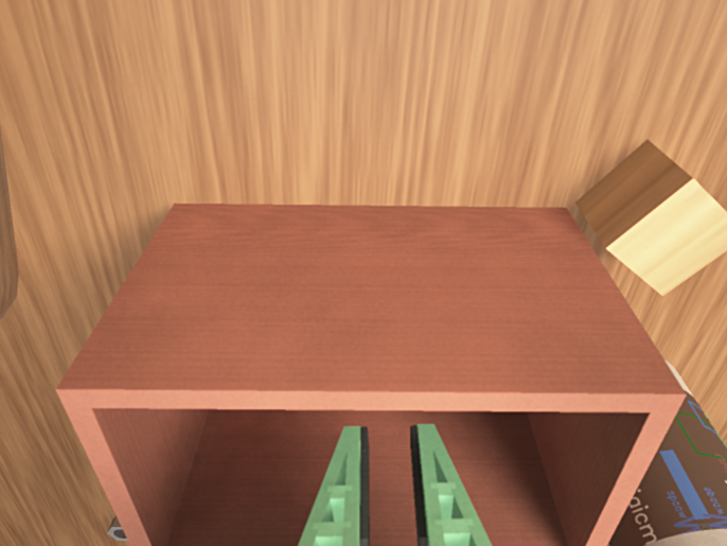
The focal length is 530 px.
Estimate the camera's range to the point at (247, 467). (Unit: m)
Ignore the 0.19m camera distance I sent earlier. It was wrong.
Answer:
0.16m.
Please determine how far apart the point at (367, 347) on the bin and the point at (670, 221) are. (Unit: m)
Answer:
0.09m.
